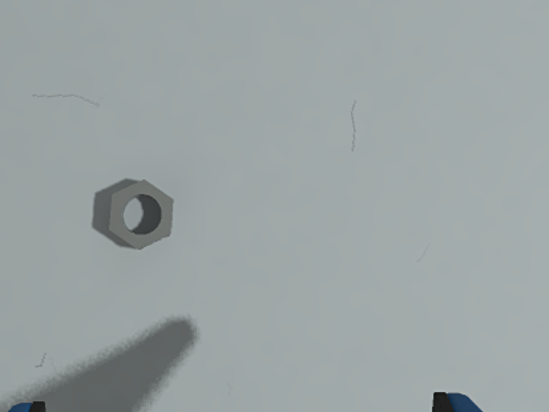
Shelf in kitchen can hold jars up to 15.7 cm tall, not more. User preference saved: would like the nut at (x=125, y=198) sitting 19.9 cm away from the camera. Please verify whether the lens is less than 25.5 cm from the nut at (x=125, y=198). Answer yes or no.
Yes

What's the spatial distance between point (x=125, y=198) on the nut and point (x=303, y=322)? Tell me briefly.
Looks like 5.9 cm.

